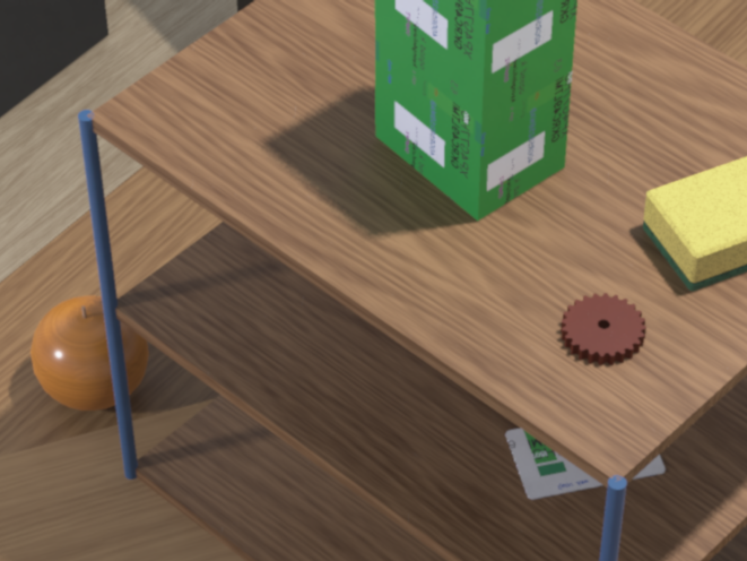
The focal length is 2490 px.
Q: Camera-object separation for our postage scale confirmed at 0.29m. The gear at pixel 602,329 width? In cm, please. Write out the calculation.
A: Depth ≈ 134.2 cm
Endpoints: (561, 322), (644, 336)
Apparent span = √((644 − 561)² + (336 − 322)²) = 84 px
Physical span = depth × apparent span / focal length = 134.2 × 84 / 2490 = 4.5 cm
